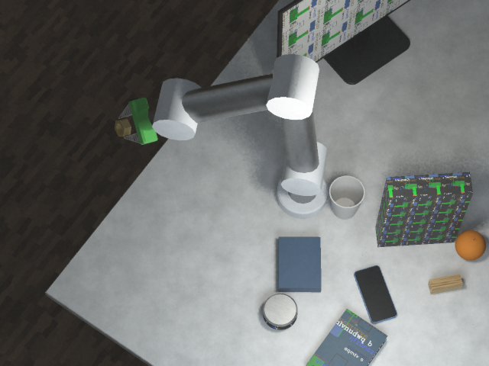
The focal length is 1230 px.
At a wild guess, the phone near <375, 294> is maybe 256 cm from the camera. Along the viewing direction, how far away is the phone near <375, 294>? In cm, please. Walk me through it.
Physical size ≈ 13.8 cm
Endpoints: (366, 269), (385, 320)
Size in pixels = √((385 − 366)² + (320 − 269)²) = 54 px
Distance from the camera = focal length × physical size / size in pixels = 1230 × 13.8 / 54 = 314.3 cm
